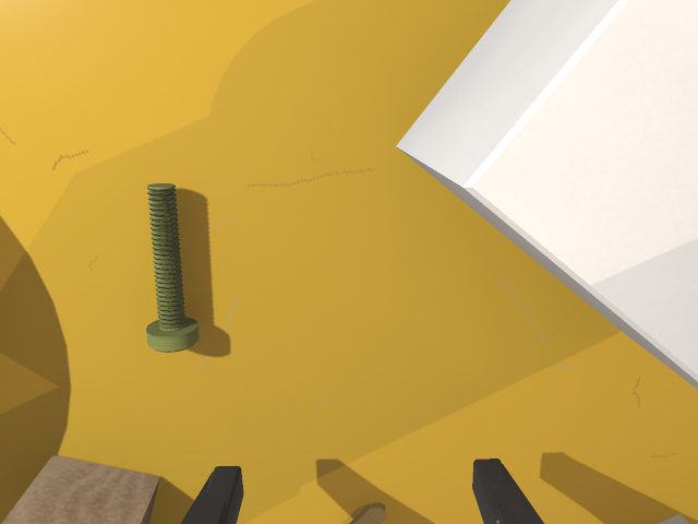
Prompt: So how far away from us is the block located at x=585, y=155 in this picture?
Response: 8.2 cm

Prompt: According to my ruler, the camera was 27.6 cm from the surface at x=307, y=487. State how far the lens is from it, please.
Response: 27.6 cm

